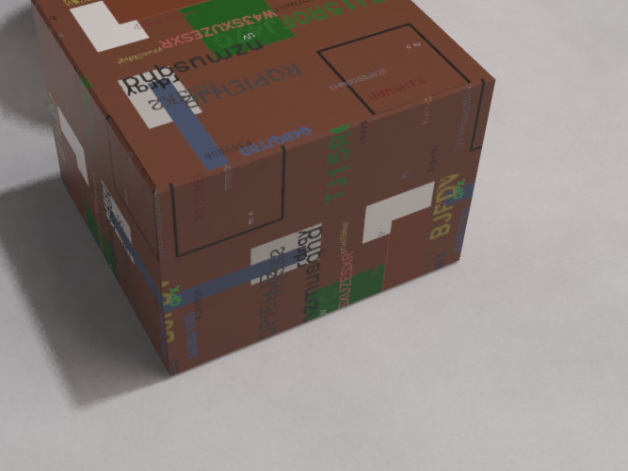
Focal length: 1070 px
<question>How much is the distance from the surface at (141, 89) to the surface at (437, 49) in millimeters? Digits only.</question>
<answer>68</answer>
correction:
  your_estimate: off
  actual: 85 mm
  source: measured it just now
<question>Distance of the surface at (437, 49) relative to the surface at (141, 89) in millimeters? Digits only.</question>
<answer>85</answer>
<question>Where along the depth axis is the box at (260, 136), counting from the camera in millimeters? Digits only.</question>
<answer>278</answer>
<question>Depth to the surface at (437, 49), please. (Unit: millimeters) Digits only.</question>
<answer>307</answer>
